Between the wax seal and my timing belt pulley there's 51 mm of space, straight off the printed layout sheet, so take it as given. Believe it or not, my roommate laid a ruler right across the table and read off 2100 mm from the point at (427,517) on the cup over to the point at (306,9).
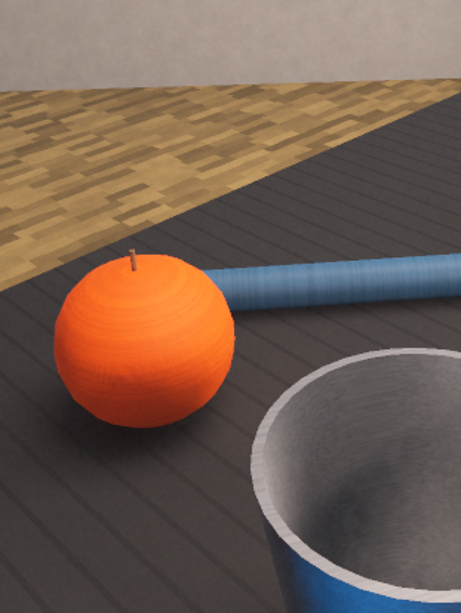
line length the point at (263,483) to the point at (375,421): 45 mm
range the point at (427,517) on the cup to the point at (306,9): 2100 mm
